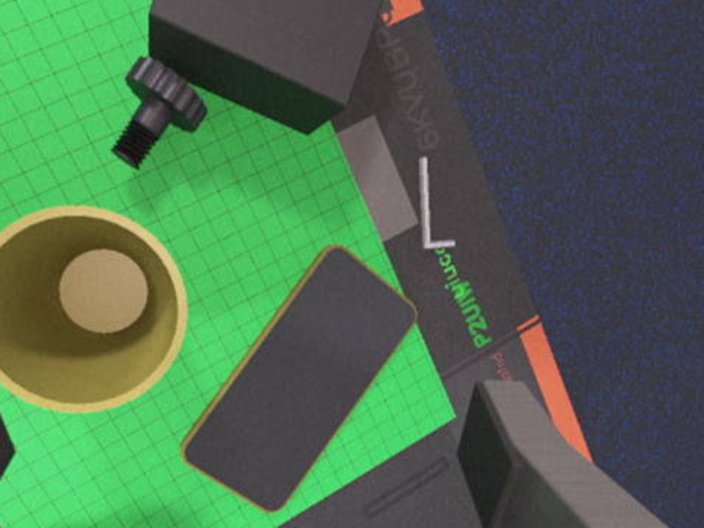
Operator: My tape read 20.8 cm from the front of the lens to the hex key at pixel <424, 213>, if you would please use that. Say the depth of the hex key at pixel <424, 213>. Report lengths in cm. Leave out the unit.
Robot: 20.8
